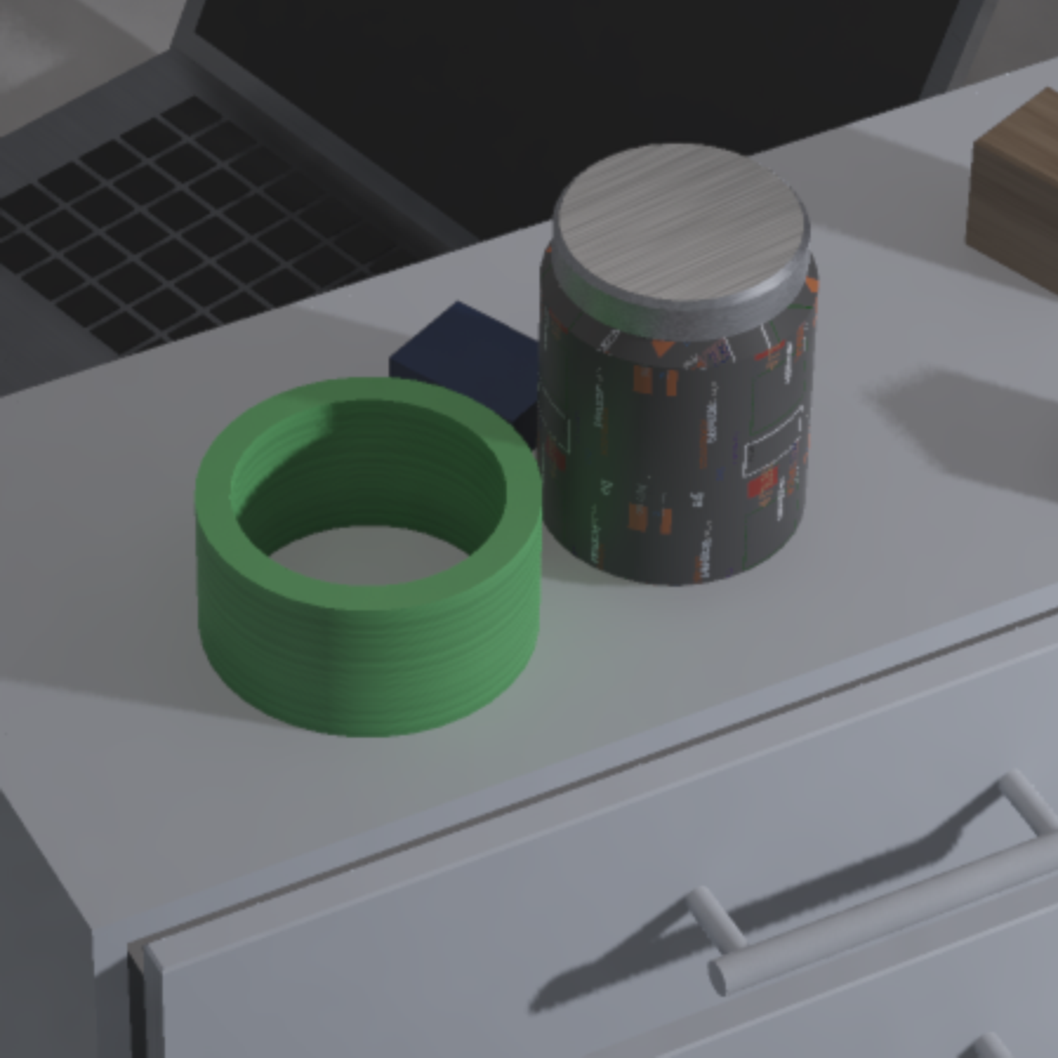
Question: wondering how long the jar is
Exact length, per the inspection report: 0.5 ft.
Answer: 0.5 ft.

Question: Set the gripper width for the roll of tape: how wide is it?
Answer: 0.4 ft.

